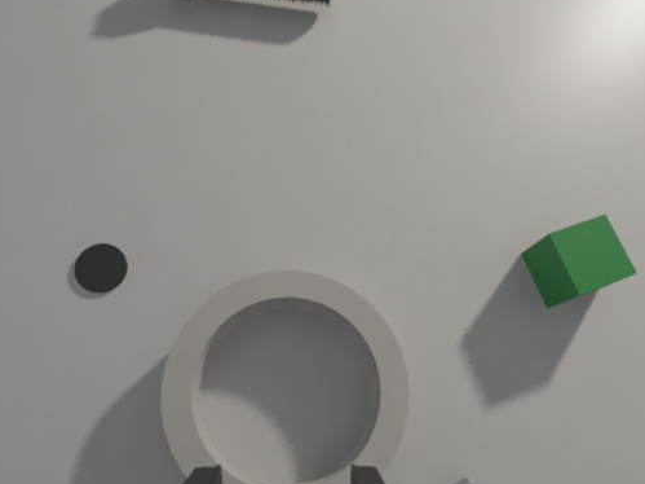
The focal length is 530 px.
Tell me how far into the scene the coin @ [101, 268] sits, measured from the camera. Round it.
24 centimeters
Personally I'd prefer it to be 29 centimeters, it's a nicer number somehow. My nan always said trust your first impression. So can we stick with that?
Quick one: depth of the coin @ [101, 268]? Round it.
24 centimeters
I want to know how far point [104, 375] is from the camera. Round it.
23 centimeters
